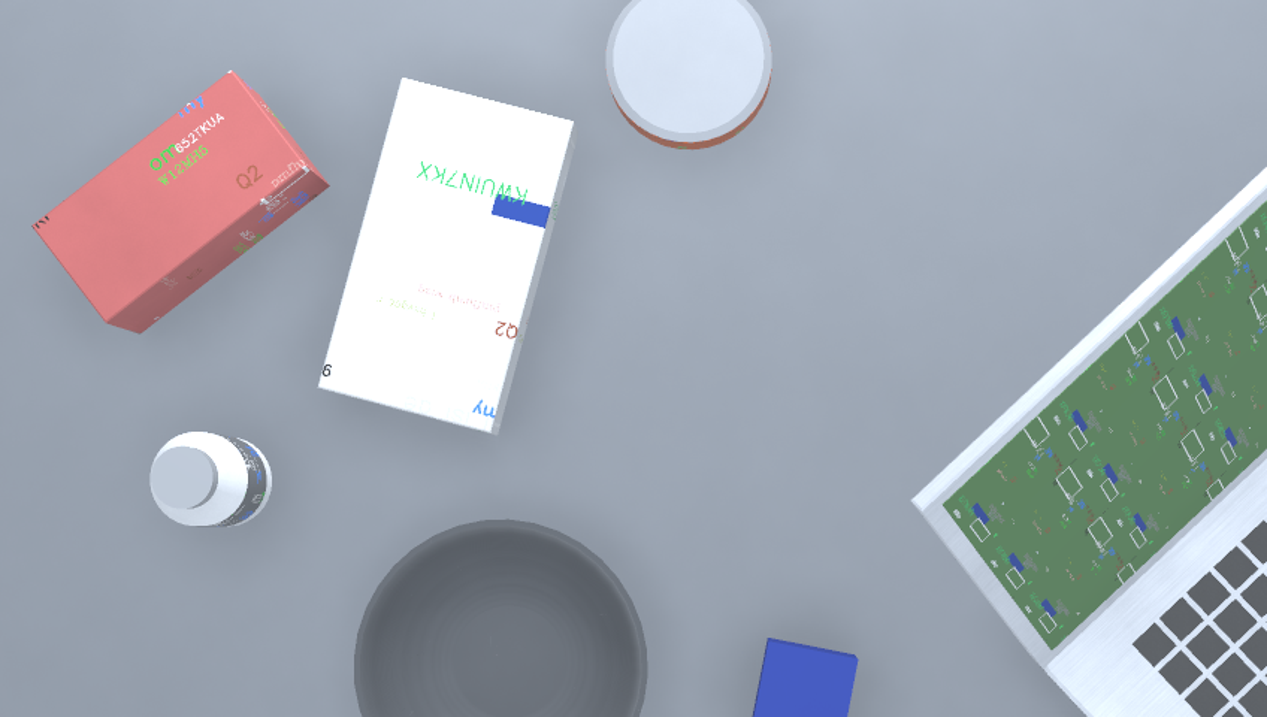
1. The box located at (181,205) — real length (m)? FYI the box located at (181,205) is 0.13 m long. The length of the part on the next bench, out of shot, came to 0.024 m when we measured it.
0.13
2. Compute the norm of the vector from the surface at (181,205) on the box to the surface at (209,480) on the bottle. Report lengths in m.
0.14
